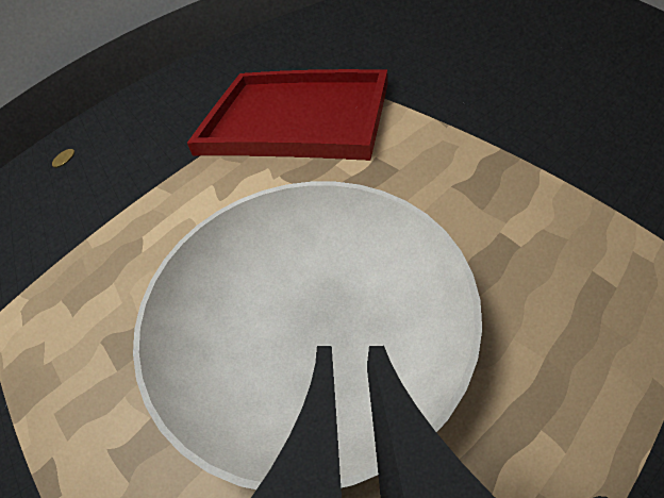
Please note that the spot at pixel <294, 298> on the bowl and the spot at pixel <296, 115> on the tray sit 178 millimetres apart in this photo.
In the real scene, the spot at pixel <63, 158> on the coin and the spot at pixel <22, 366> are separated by 240 millimetres, point to point.
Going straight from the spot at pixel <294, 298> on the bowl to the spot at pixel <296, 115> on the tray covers 178 millimetres.
